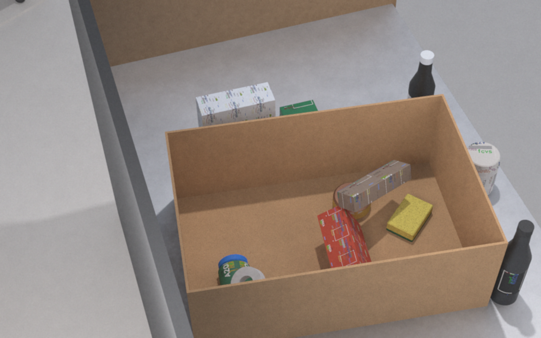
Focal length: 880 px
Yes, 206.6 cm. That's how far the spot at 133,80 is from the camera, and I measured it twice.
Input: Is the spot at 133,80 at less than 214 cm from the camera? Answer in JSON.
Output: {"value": true}
